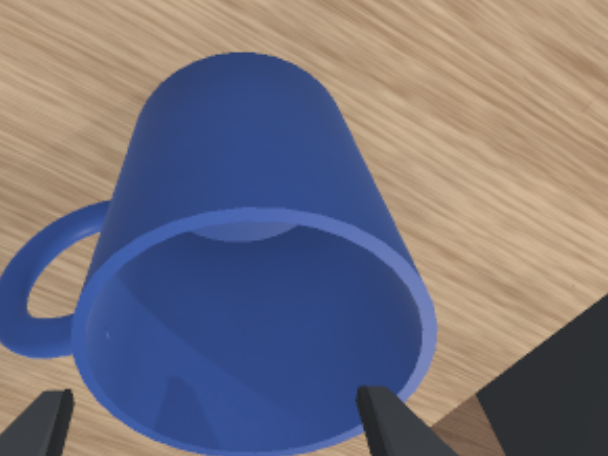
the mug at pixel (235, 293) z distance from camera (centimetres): 18
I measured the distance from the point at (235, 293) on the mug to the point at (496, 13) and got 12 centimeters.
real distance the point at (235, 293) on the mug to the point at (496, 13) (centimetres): 12
